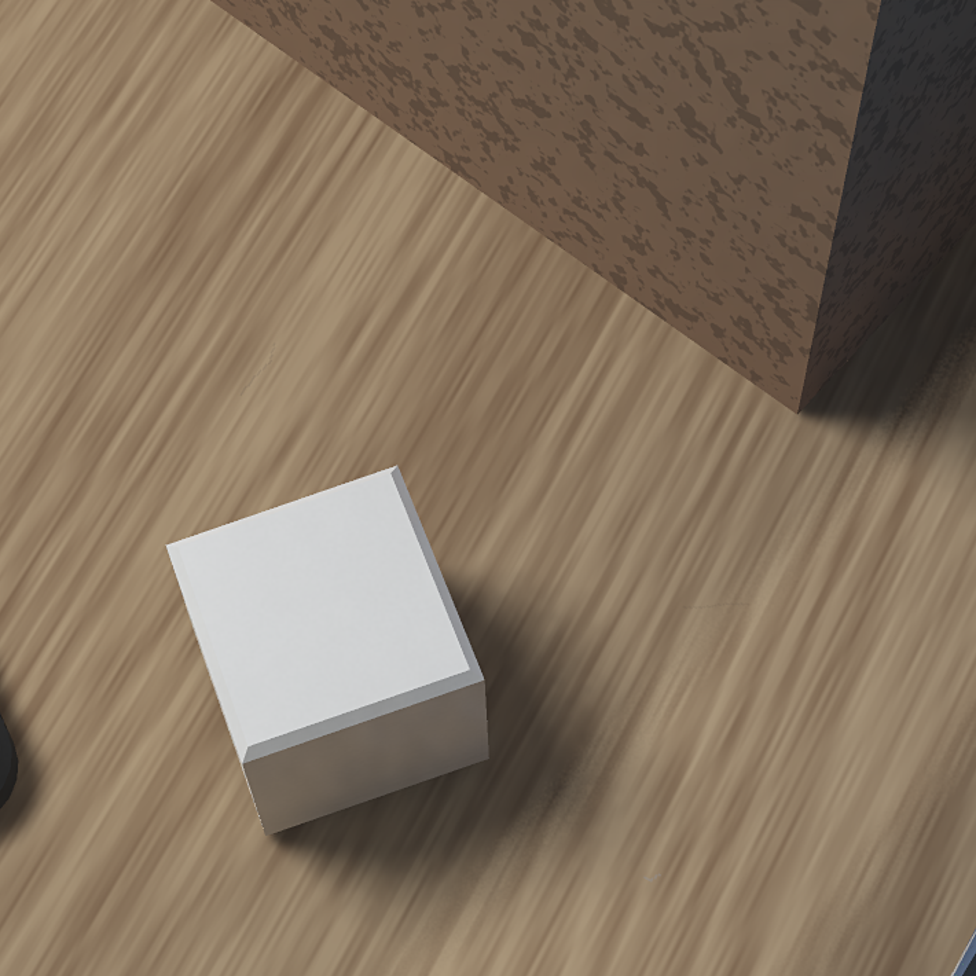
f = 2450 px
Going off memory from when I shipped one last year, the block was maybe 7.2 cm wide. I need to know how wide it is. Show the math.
Depth ≈ 33.1 cm
Endpoints: (215, 691), (454, 608)
Span in pixels = √((454 - 215)² + (691 - 608)²) = 253 px
True span = depth × span in pixels / focal length = 33.1 × 253 / 2450 = 3.4 cm
